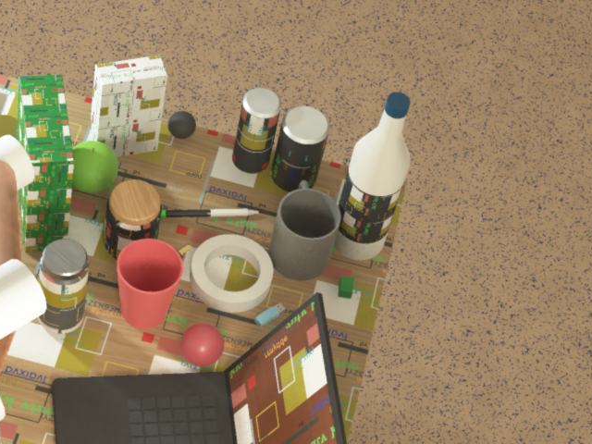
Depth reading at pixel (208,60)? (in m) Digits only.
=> 3.9
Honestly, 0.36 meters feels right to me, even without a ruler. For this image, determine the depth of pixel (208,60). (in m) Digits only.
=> 3.9
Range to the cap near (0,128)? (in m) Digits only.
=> 2.54
